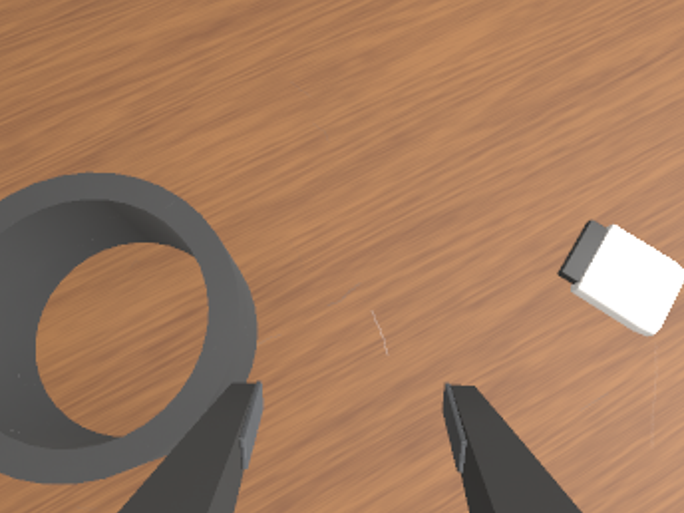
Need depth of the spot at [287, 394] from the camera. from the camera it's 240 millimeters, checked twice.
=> 240 millimeters
